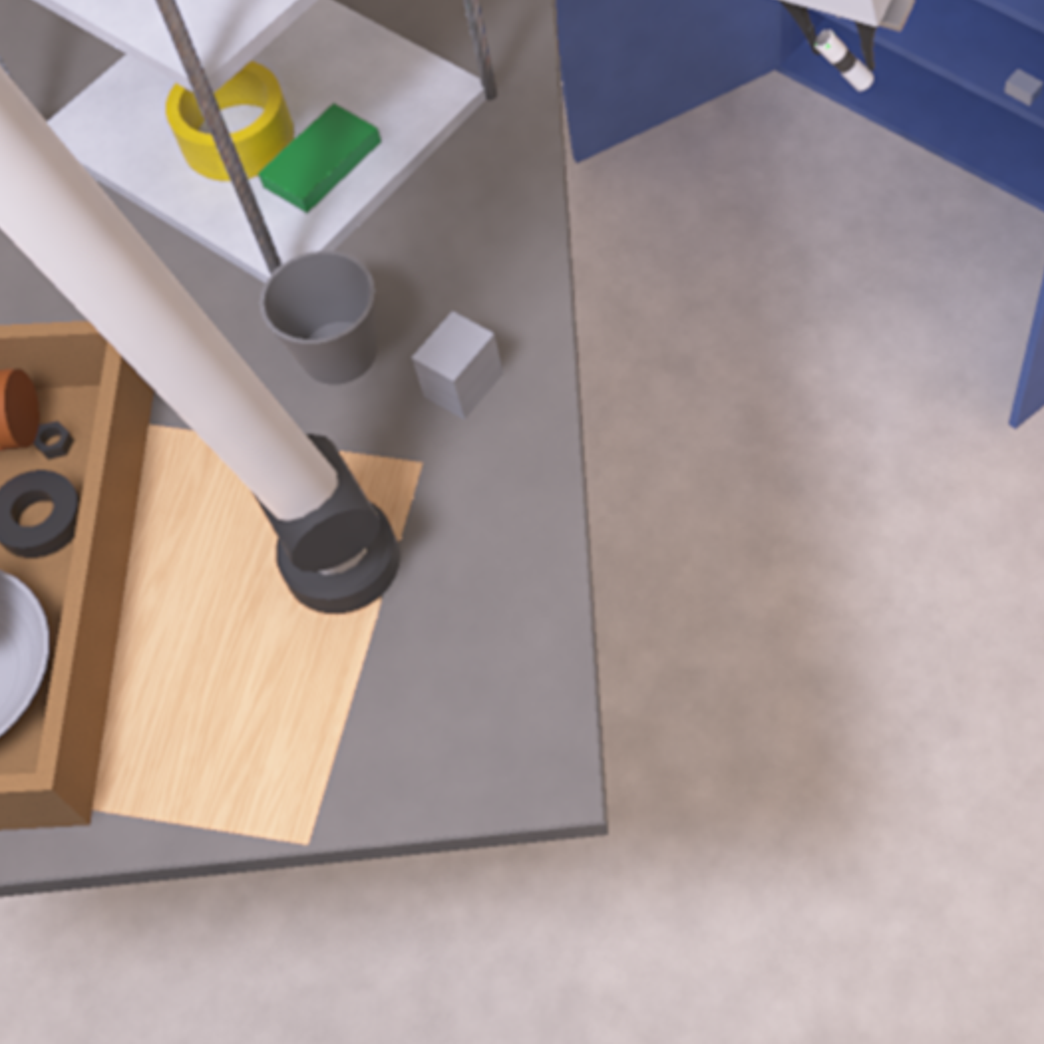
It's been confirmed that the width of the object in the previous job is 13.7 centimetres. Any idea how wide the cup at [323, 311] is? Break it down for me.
Depth ≈ 135.8 cm
Endpoints: (265, 320), (375, 315)
Apparent size = sqrt((375 - 265)^2 + (320 - 315)^2) = 110 px
Focal length ≈ 1690 px
Physical size = depth * apparent size / focal length = 135.8 * 110 / 1690 = 8.8 cm
